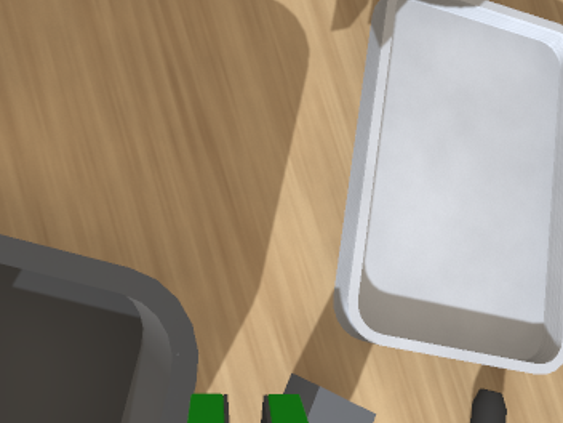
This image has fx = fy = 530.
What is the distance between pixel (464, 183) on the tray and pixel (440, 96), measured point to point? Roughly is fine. 5 centimeters
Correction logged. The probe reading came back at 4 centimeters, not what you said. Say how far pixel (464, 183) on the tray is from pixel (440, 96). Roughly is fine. 4 centimeters
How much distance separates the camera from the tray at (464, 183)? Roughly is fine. 25 centimeters
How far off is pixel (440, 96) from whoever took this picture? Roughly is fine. 25 centimeters
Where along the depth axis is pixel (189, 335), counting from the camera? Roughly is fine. 13 centimeters
